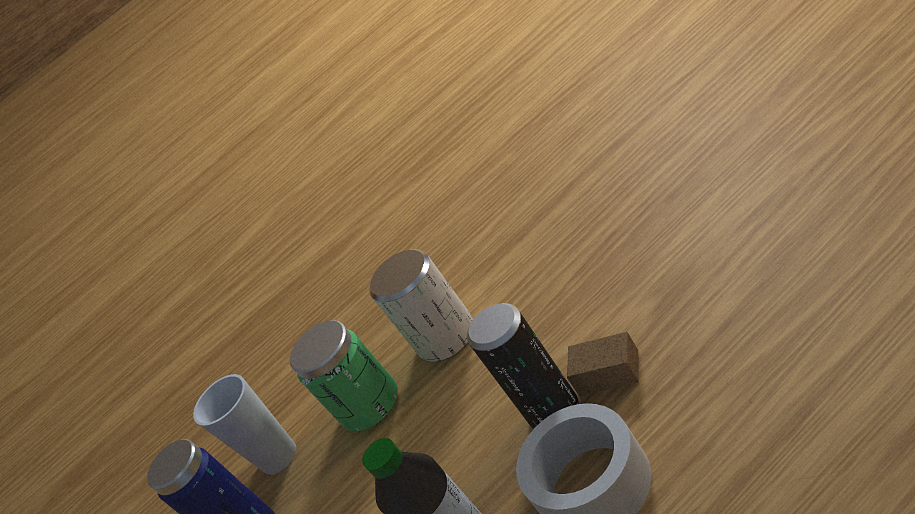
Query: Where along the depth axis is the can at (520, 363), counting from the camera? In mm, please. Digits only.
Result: 835
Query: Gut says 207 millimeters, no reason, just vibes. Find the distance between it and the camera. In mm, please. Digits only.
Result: 835
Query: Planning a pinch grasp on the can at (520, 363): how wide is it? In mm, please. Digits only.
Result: 51
